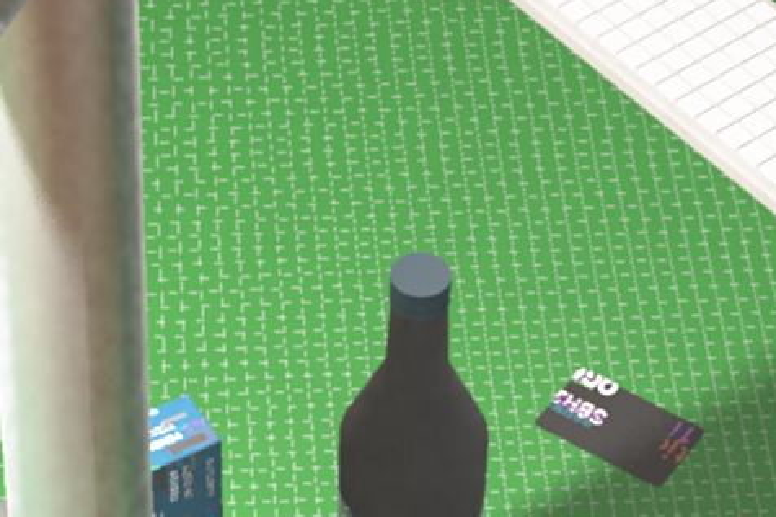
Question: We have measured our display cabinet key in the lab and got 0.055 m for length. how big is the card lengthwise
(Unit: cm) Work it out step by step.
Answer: Depth: about 196.2 cm
Endpoints: (557, 396), (681, 458)
Apparent size = sqrt((681 - 557)^2 + (458 - 396)^2) = 139 px
Focal length: about 3370 px
Physical size = depth * apparent size / focal length = 196.2 * 139 / 3370 = 8.1 cm
